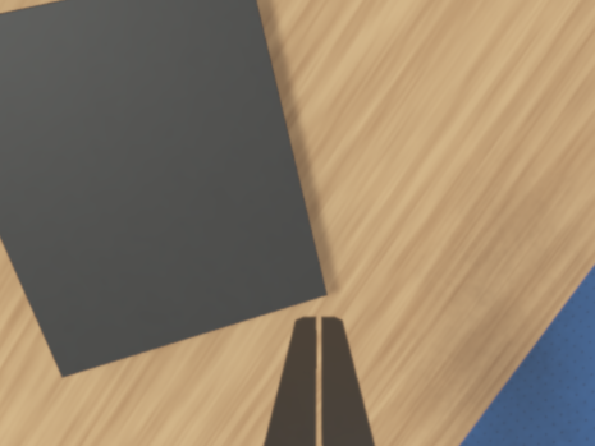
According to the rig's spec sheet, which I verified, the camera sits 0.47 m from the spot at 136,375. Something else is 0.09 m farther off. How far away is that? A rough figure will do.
0.56 m
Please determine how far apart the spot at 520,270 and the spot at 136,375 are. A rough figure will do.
around 0.36 m
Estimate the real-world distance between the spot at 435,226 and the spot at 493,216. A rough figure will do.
around 0.06 m
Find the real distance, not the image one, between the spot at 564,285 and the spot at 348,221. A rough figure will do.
around 0.24 m
